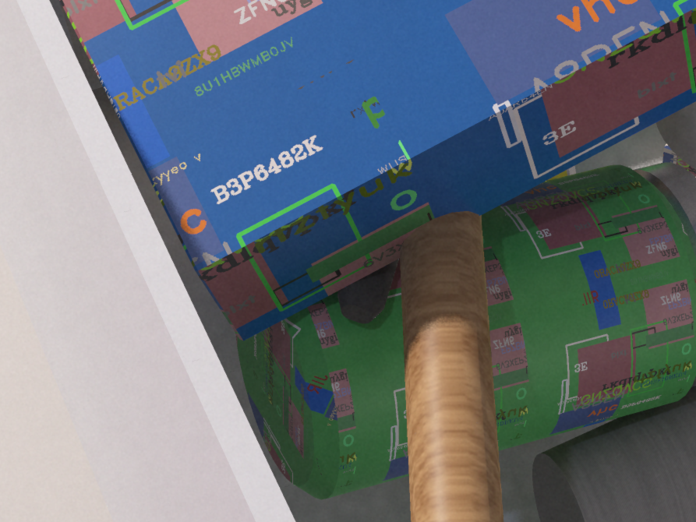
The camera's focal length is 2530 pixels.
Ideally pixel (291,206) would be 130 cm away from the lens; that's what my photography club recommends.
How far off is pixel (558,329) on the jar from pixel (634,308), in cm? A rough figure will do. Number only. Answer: 3
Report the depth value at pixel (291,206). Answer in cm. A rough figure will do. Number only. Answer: 71
